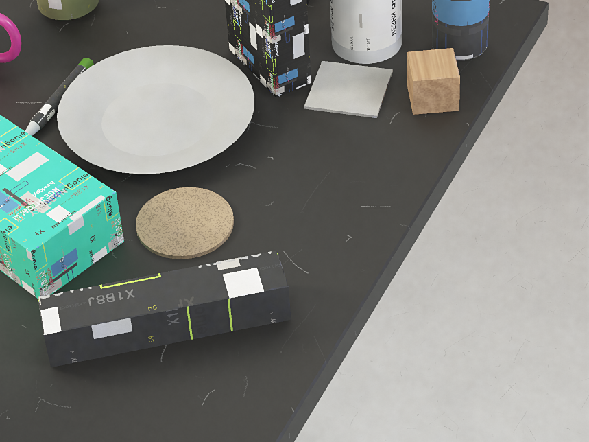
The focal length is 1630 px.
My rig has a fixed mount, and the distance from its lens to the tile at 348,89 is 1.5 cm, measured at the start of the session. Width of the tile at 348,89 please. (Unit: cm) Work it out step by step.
1.5 cm can't be right, so I'll go by the picture.
Depth: about 153.1 cm
Edges: (313, 84), (385, 93)
Apparent size = sqrt((385 - 313)^2 + (93 - 84)^2) = 73 px
Actual size = depth * apparent size / focal length = 153.1 * 73 / 1630 = 6.9 cm
